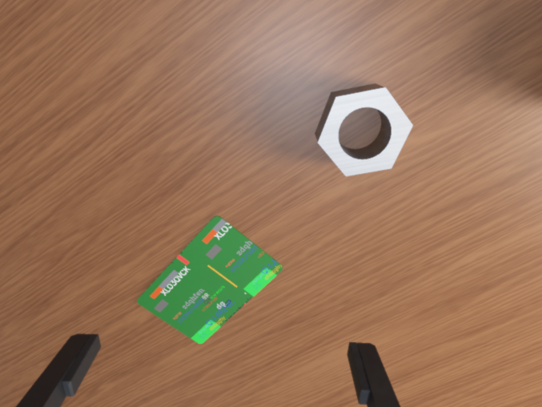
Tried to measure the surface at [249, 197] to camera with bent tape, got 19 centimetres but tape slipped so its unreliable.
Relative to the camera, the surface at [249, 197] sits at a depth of 20.8 centimetres.
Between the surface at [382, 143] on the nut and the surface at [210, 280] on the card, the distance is 13.2 centimetres.
